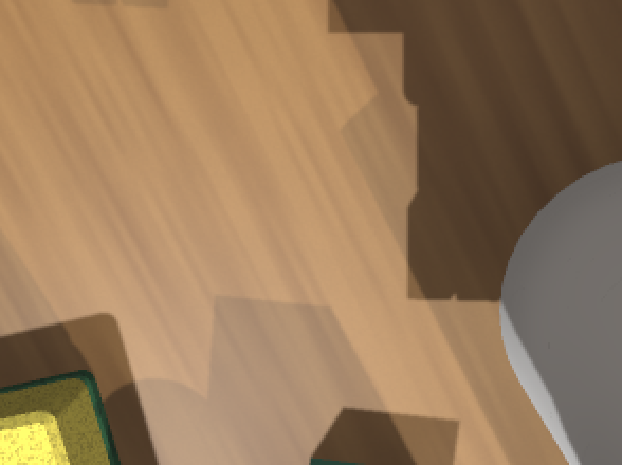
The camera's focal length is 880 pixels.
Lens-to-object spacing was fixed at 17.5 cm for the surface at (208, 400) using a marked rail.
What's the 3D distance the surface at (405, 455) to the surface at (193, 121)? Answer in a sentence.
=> Between the surface at (405, 455) and the surface at (193, 121), the distance is 7.8 cm.
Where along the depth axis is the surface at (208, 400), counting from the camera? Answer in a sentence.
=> Along the camera's viewing axis, the surface at (208, 400) is 17.5 cm out.
